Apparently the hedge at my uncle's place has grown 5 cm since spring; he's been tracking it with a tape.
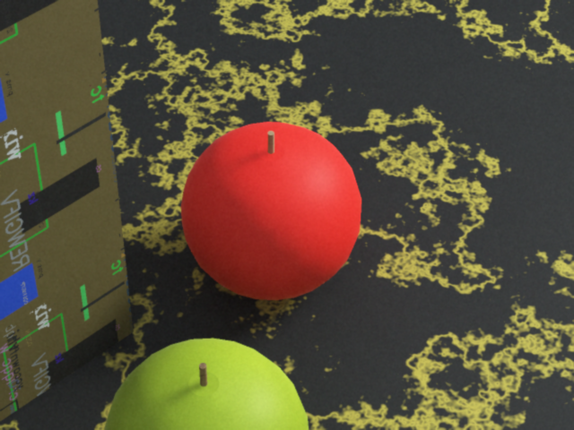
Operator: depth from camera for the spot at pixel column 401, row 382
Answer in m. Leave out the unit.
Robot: 0.626
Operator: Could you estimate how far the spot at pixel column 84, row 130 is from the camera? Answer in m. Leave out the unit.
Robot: 0.549
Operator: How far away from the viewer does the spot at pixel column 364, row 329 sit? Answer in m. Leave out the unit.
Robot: 0.645
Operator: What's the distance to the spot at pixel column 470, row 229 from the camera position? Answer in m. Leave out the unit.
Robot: 0.682
